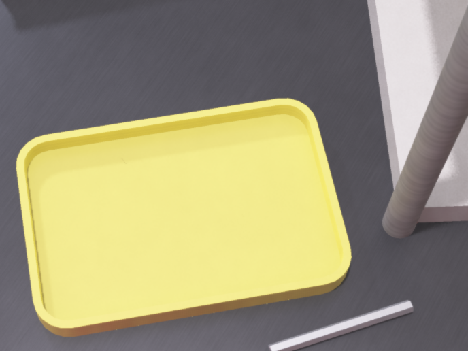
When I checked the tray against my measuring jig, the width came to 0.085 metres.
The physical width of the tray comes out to 0.085 metres.
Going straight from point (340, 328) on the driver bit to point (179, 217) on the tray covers 0.078 metres.
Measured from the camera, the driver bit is 0.406 metres away.
